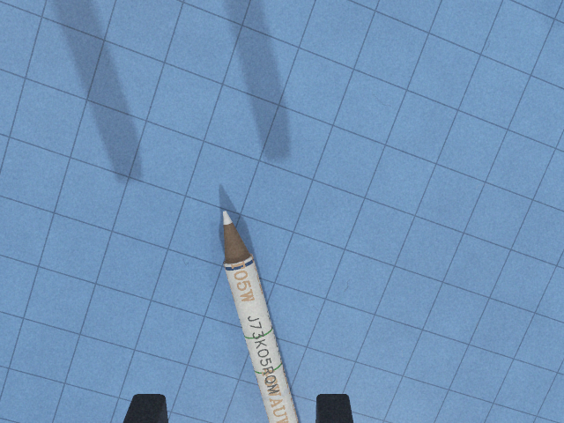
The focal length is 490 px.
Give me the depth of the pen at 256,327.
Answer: around 5.8 inches
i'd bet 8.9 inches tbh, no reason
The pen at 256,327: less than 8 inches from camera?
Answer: yep
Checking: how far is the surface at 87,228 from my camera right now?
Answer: around 5.8 inches
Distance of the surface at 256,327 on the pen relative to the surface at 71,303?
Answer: around 2.3 inches
